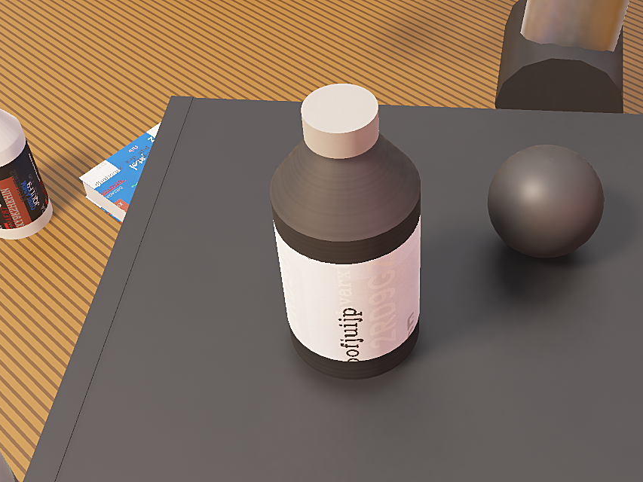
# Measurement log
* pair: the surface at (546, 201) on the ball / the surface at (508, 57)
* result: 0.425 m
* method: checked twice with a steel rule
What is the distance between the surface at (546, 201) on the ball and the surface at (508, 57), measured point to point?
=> 0.425 m
